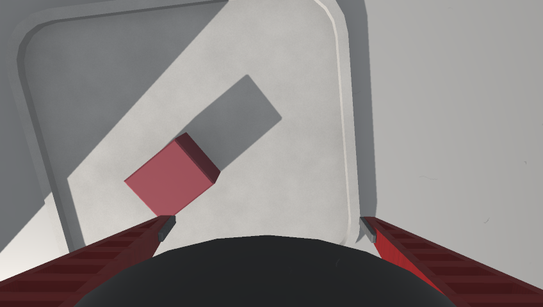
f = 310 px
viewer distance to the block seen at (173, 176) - 0.22 m
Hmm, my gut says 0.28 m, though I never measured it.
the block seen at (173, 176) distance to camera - 0.22 m
